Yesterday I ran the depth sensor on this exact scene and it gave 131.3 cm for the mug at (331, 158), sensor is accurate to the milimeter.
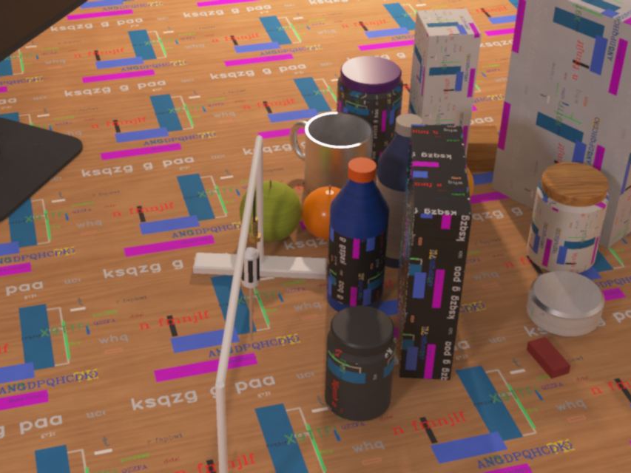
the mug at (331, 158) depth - 131.3 cm
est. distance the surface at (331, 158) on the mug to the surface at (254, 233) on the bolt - 21.7 cm
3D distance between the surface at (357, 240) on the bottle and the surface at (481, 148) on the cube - 33.9 cm
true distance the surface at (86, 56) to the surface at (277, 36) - 29.5 cm
